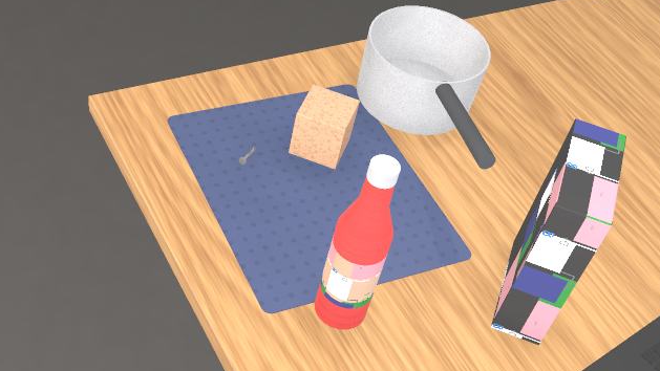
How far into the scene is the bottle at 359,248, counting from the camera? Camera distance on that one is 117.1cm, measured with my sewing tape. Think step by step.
Depth = 117.1 cm (your figure)
So the depth is 117.1 cm.
